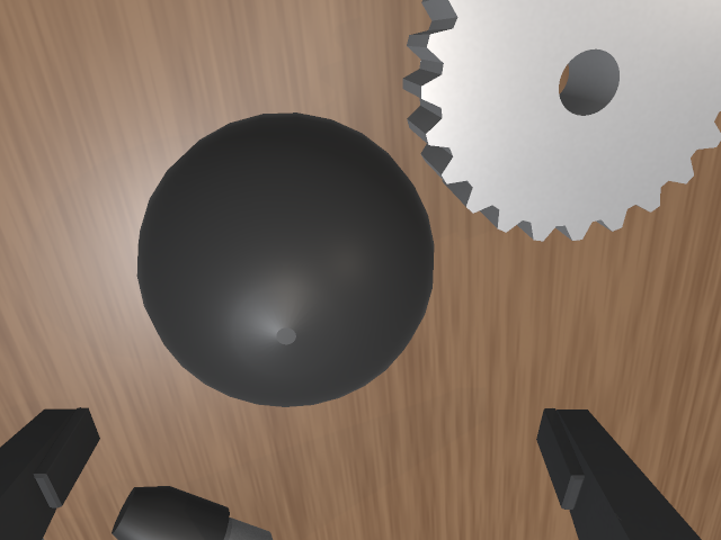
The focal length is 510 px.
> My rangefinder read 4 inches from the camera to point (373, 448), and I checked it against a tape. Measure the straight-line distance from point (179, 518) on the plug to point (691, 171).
Straight line: 3.9 inches.
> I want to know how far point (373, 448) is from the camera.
No need to estimate: it's 4 inches.
